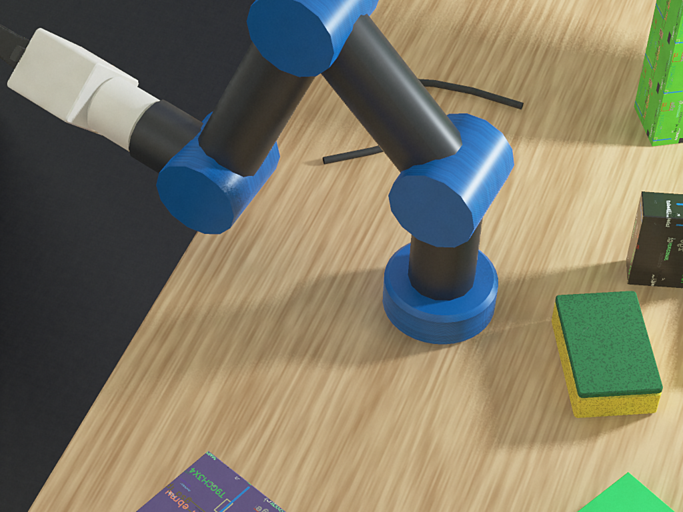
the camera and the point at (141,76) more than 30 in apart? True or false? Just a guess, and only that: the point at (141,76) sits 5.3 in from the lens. True.
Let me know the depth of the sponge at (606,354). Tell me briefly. 51.5 in from the camera.
